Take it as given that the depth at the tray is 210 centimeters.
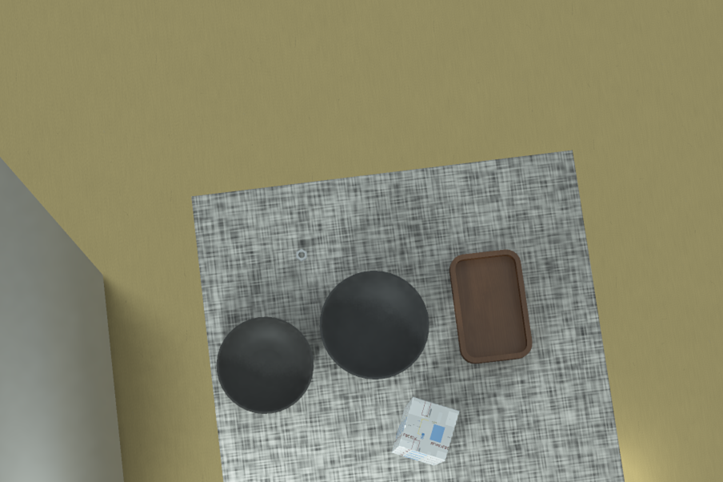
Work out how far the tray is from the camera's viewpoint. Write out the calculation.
Depth = 210.0 cm (given)
There's nothing to calculate: the depth is 210.0 cm.
